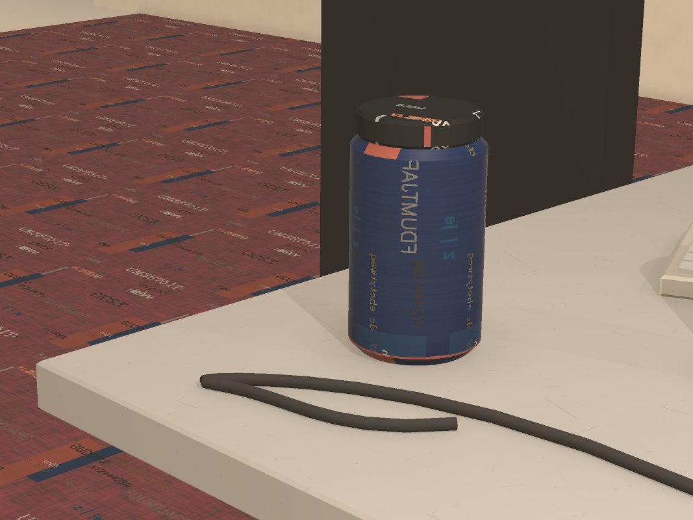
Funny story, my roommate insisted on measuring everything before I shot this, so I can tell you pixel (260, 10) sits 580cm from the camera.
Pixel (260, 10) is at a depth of 580cm.
